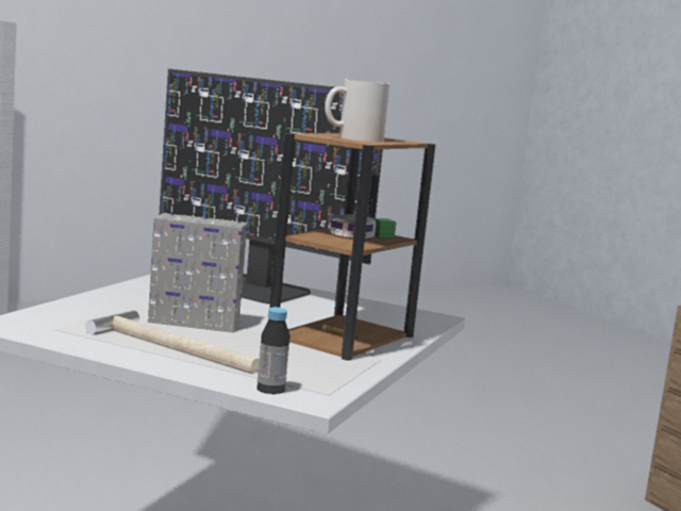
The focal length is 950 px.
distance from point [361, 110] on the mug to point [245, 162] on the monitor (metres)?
About 0.49 m
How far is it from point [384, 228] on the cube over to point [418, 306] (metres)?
About 3.37 m
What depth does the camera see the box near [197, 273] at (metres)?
About 1.77 m
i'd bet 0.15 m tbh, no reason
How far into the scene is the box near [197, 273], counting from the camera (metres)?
About 1.77 m
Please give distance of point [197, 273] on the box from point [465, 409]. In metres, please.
About 2.04 m
